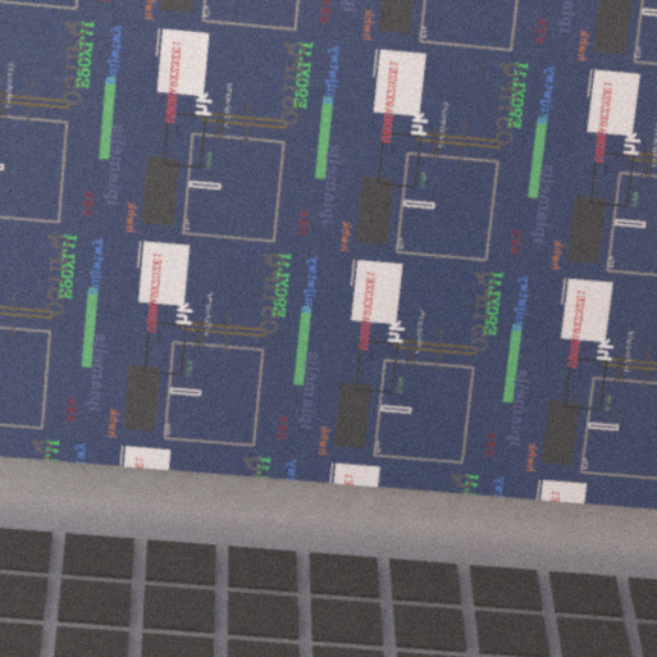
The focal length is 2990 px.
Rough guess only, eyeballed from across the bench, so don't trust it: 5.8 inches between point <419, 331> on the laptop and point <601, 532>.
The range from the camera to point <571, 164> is 27.4 inches.
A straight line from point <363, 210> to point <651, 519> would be 4.1 inches long.
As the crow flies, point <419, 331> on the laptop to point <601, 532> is 2.7 inches.
